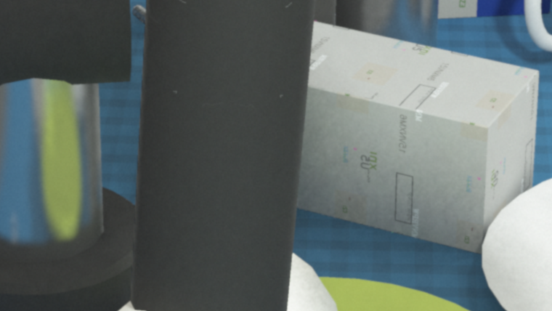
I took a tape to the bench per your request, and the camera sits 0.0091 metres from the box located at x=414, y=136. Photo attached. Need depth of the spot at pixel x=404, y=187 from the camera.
Around 1.366 metres
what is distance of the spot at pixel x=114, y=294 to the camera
Around 1.289 metres
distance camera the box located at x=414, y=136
About 1.349 metres, going by the photo. Is 0.0091 metres a typo?
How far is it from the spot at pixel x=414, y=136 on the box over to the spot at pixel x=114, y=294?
Around 0.186 metres
